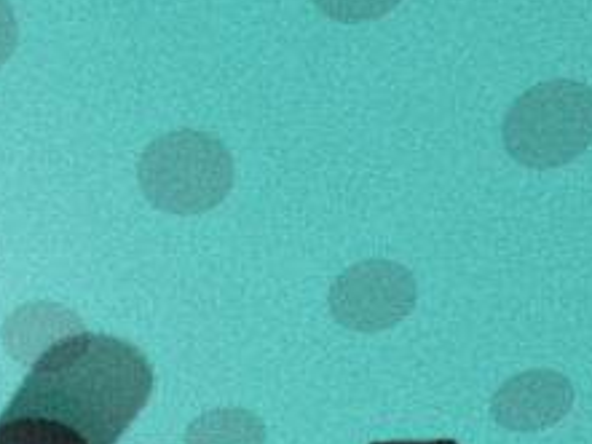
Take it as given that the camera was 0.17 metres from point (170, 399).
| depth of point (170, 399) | 0.17 metres |
